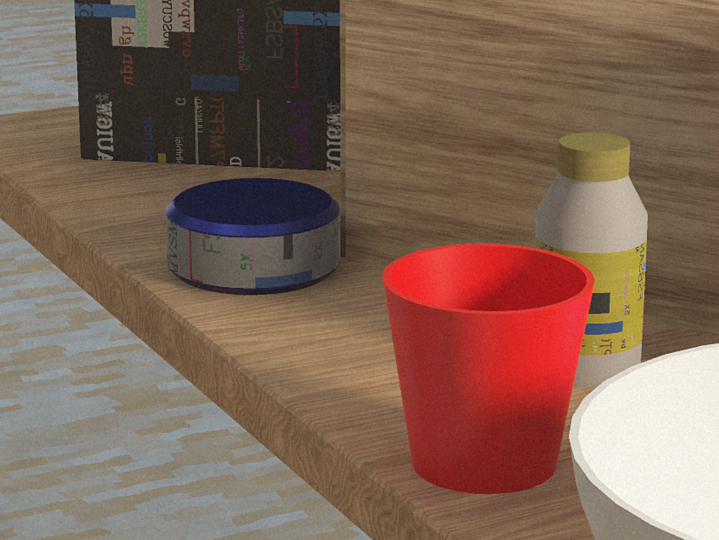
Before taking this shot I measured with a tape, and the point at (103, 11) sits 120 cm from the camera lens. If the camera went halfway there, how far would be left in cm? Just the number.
60

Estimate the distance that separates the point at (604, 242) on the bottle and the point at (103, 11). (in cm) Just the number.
40.6

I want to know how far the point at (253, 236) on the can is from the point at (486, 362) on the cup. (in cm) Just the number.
24.1

